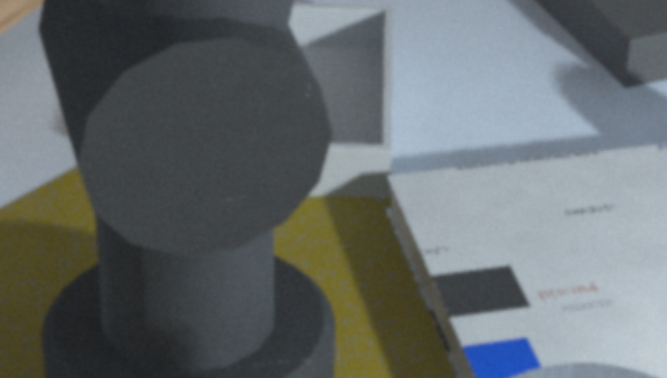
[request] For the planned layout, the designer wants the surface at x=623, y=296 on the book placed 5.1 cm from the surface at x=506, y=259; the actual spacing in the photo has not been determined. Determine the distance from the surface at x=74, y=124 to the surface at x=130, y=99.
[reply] around 2.4 cm
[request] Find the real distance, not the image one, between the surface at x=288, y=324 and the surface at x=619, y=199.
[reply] around 16.5 cm
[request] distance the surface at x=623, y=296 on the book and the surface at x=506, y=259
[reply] around 4.7 cm
